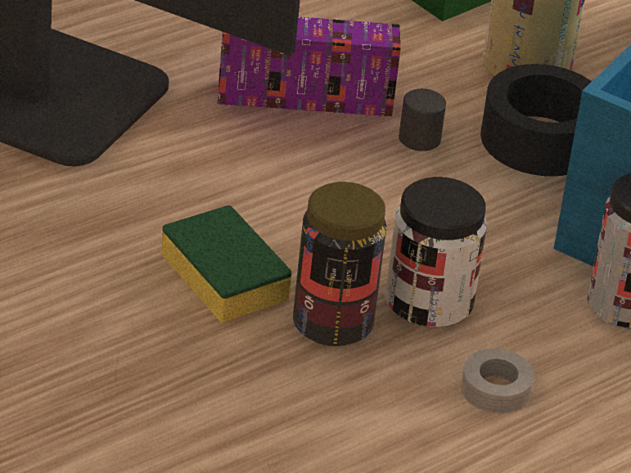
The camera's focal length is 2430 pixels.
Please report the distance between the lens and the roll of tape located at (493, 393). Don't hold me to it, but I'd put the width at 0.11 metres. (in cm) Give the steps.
Physical size ≈ 5.7 cm
Endpoints: (463, 375), (532, 386)
Size in the image = √((532 − 463)² + (386 − 375)²) = 70 px
Depth = focal length × physical size / size in the image = 2430 × 5.7 / 70 = 197.9 cm
